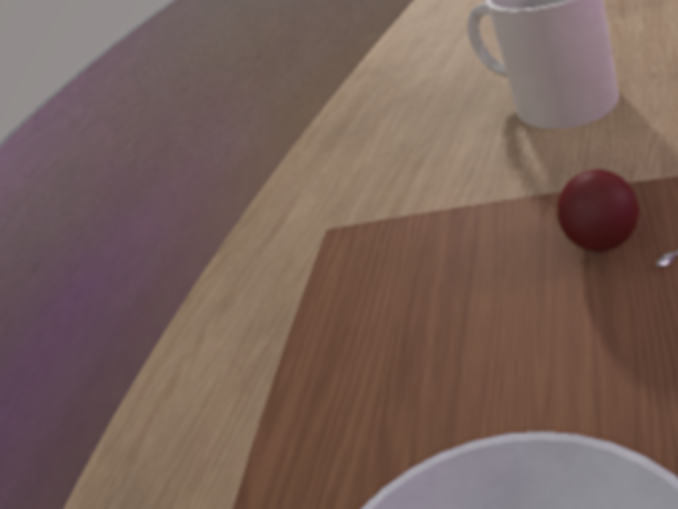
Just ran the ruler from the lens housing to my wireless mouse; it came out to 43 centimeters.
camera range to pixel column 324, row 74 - 86.6 centimeters.
